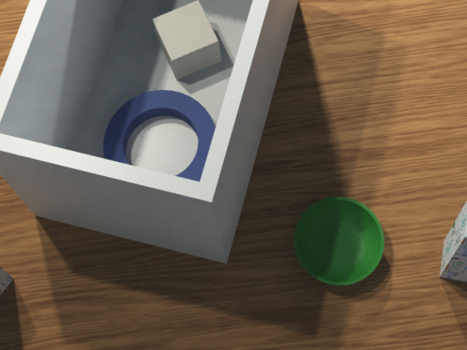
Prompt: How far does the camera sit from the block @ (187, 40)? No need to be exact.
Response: Around 1.06 meters.

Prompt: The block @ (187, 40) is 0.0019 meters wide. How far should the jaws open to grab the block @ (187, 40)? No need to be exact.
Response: I think there's been a mix-up: it looks like 0.05 meters, not 0.0019 meters.

